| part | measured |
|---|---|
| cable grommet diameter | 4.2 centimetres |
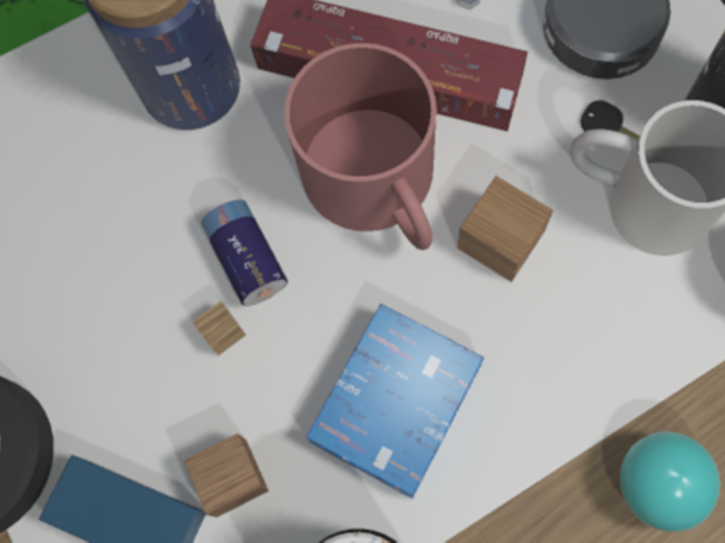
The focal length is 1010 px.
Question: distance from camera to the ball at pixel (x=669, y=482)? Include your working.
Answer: Physical size ≈ 5.4 cm
Opposite edges: (620, 482), (718, 482)
Size in the image = 718 − 620 = 98 px
Depth = focal length × physical size ÷ size in the image = 1010 × 5.4 ÷ 98 = 55.7 cm
